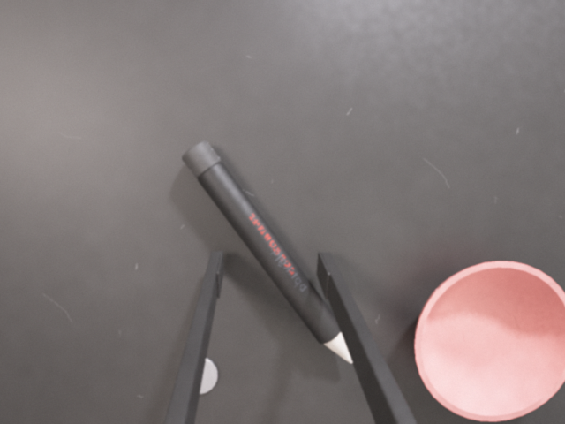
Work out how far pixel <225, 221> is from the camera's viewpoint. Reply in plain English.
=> Pixel <225, 221> sits 176 millimeters from the camera.
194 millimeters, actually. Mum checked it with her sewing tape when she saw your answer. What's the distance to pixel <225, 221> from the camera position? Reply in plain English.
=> The camera sees pixel <225, 221> at a depth of 194 millimeters.
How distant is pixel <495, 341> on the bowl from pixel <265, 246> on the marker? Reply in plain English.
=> Straight-line distance, pixel <265, 246> on the marker to pixel <495, 341> on the bowl: 155 millimeters.
